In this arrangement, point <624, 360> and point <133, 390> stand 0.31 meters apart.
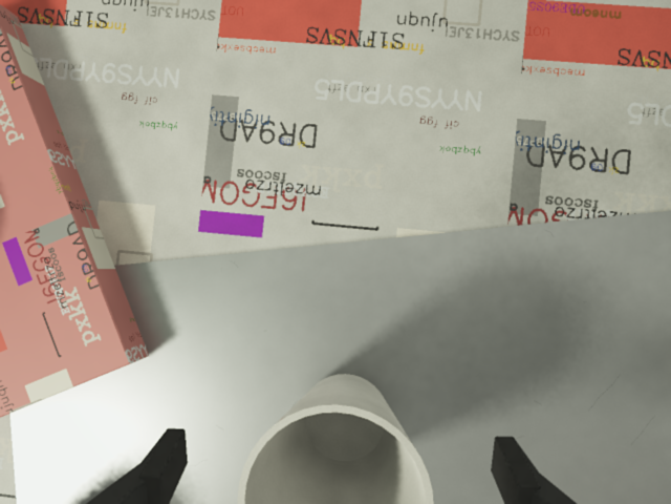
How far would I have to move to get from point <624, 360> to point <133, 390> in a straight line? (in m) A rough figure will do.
0.31 meters.
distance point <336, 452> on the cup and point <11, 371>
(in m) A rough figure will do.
0.2 meters.
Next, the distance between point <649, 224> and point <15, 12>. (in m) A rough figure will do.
0.44 meters.
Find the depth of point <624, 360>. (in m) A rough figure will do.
0.3 meters.
